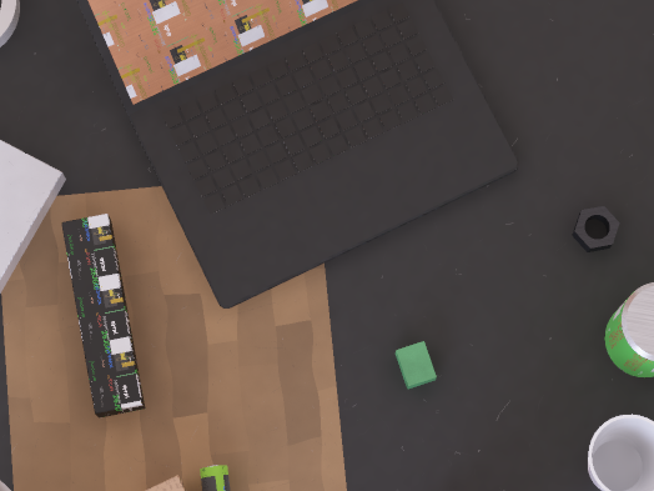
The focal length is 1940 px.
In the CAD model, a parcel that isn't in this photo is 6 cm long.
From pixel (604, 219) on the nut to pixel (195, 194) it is 40 cm.
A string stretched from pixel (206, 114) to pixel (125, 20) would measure 13 cm.
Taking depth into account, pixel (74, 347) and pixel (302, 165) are 28 cm apart.
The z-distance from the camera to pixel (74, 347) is 185 cm.
